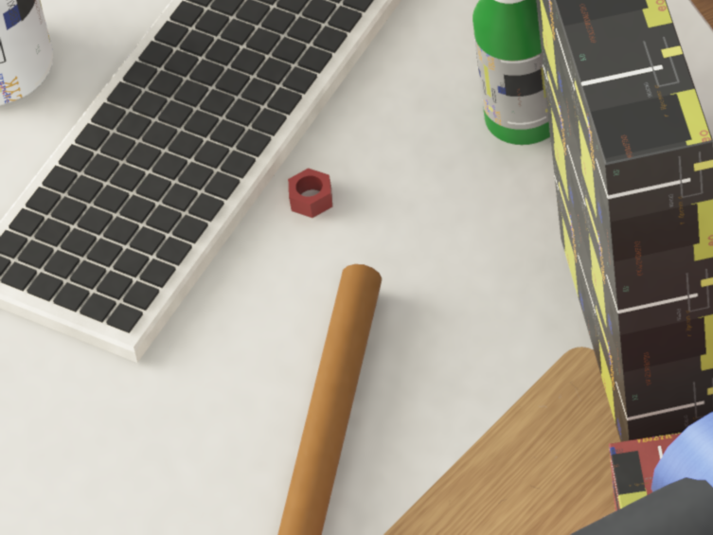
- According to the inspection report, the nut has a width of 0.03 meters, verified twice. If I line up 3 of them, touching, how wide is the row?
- 0.09 meters.
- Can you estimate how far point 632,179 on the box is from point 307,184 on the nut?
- Approximately 0.47 meters.
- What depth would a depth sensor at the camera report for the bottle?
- Approximately 2.74 meters.
